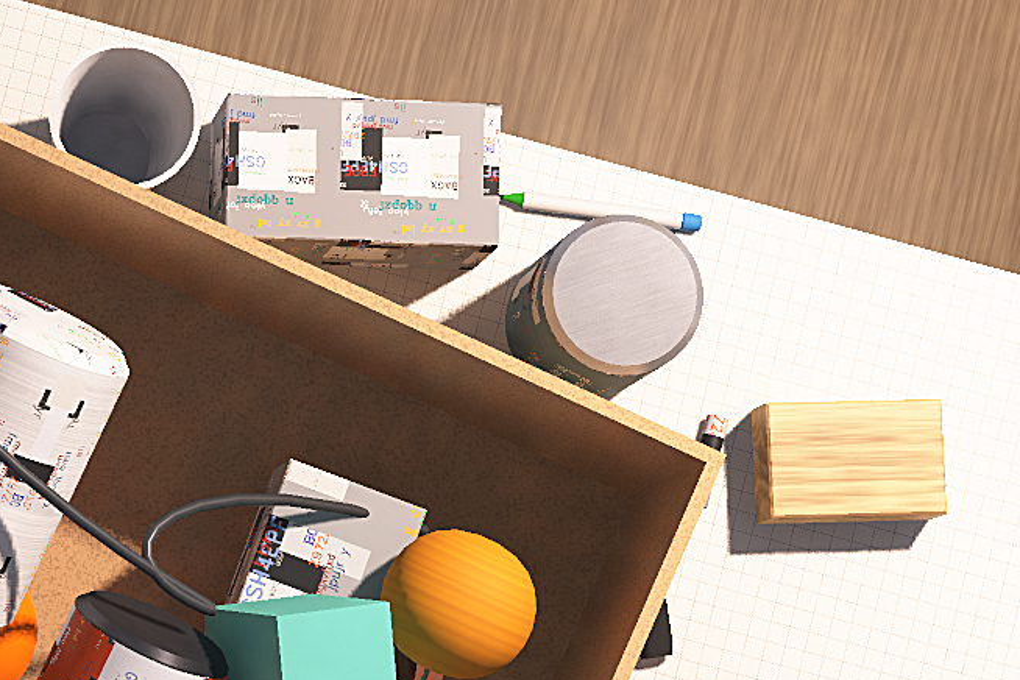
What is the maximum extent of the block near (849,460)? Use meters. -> 0.09
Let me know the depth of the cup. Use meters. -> 2.15
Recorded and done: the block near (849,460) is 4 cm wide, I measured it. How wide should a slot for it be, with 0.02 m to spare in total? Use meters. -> 0.06
